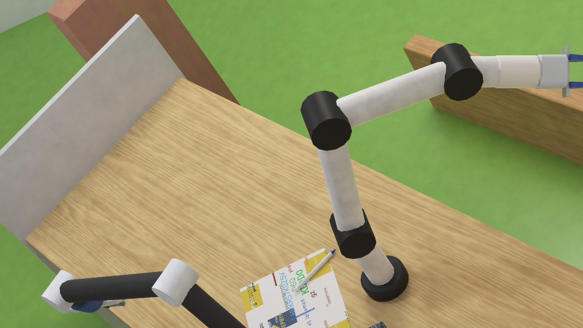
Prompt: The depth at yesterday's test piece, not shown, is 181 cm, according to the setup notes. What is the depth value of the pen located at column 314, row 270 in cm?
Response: About 222 cm.

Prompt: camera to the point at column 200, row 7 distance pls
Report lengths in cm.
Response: About 480 cm.

